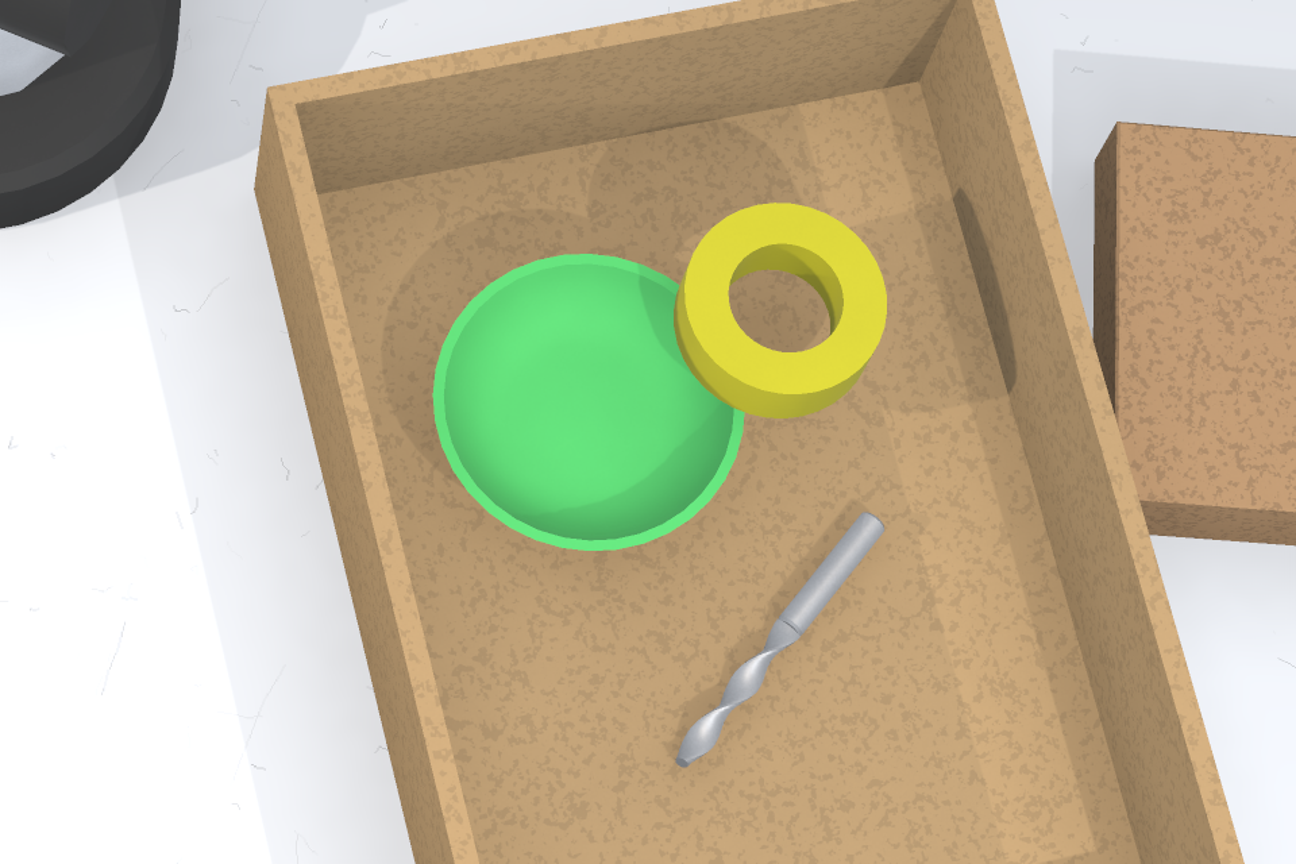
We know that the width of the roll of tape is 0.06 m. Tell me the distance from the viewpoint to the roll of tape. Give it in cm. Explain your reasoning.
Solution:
Real size ≈ 6.0 cm (your figure)
Opposite edges: (689, 265), (870, 355)
Size in pixels = √((870 - 689)² + (355 - 265)²) = 202 px
Focal length ≈ 4800 px
Depth = focal length × real size / size in pixels = 4800 × 6.0 / 202 = 142.6 cm
